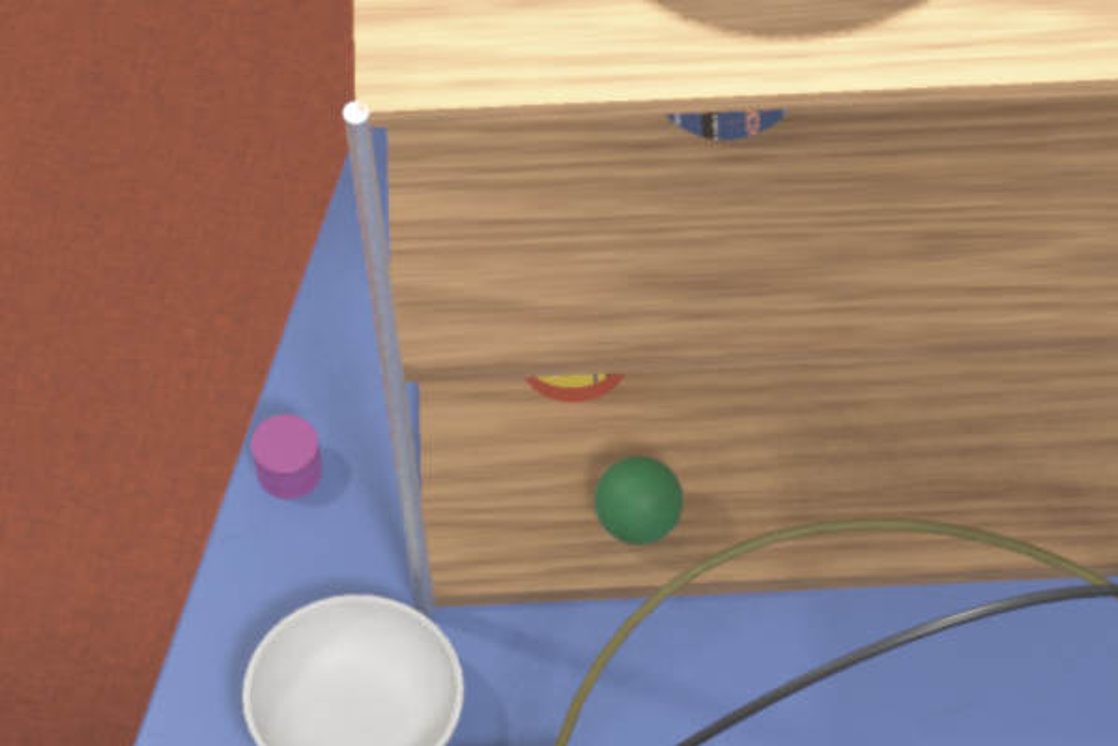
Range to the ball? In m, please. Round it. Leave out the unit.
3.2

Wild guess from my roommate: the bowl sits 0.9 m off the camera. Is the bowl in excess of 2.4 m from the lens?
Yep

